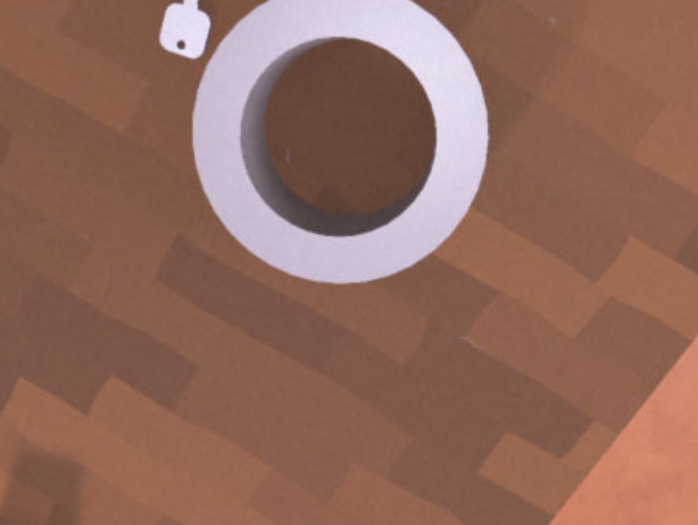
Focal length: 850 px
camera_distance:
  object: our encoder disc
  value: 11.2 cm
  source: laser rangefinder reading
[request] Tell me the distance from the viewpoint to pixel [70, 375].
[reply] 41.5 cm
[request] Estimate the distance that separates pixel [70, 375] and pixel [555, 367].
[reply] 23.4 cm
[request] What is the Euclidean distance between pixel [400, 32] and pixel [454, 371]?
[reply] 16 cm
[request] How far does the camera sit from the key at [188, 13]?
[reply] 36.4 cm
